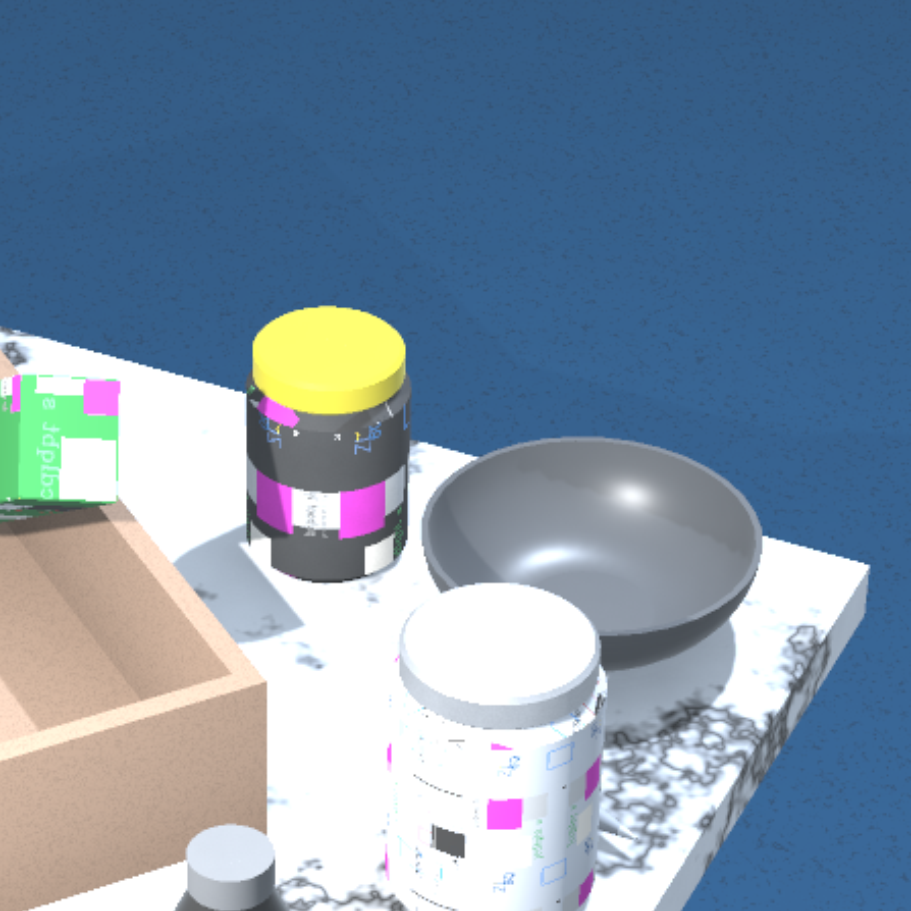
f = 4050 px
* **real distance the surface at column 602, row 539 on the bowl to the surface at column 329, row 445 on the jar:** 0.14 meters
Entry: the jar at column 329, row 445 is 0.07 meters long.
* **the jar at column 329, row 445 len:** 0.07 meters
